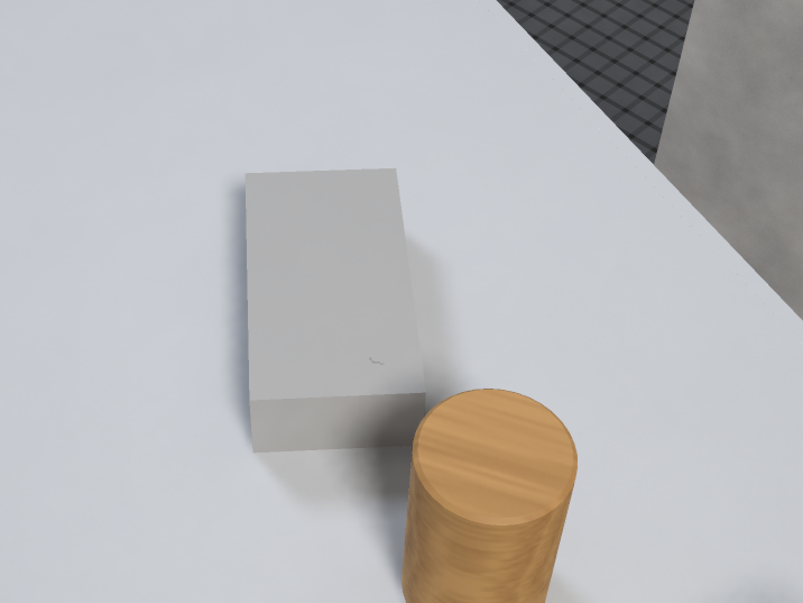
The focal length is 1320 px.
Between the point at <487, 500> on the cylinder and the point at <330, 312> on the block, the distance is 6.3 centimetres.
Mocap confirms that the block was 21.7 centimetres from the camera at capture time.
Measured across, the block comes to 2.7 centimetres.
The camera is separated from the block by 21.7 centimetres.
